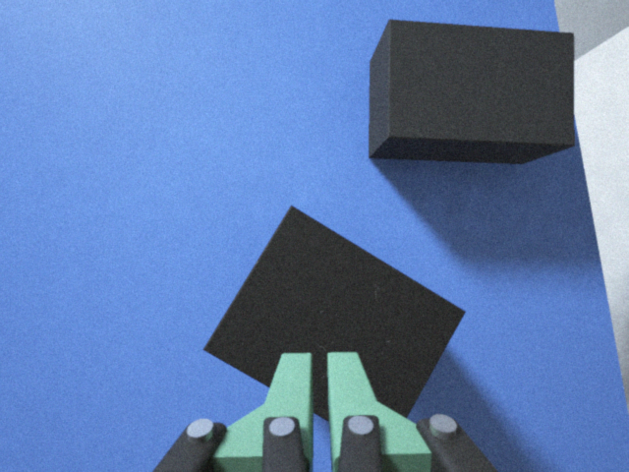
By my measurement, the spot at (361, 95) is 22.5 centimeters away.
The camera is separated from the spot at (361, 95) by 22.5 centimeters.
